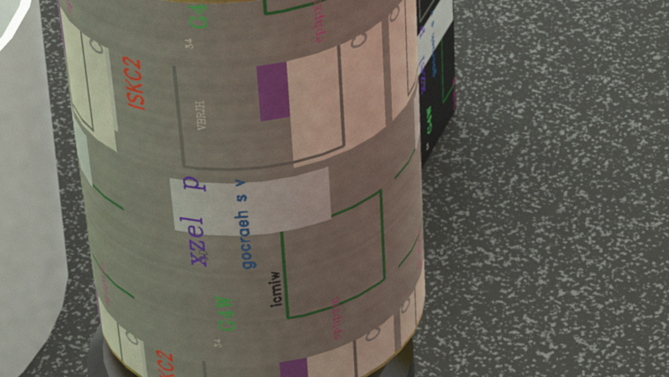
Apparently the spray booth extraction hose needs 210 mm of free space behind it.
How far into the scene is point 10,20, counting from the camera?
799 mm
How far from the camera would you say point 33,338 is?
770 mm
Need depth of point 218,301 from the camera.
504 mm
